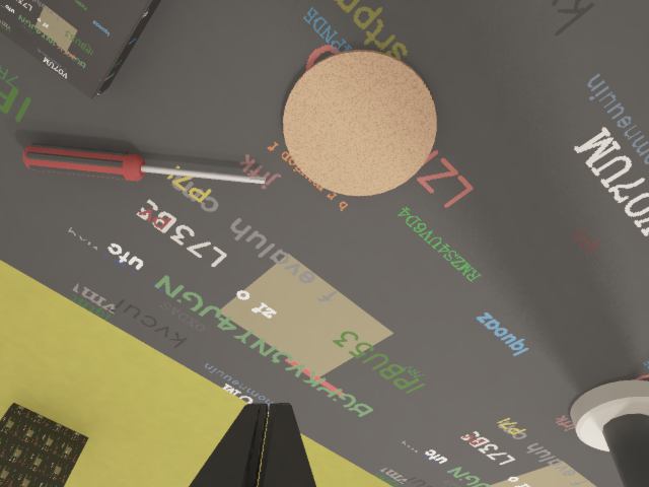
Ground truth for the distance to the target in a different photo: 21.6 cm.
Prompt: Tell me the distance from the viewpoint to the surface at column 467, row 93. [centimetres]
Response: About 28.2 cm from the camera.

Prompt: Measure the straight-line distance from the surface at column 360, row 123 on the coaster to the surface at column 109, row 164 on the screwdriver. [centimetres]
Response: Roughly 16.8 cm in a straight line.

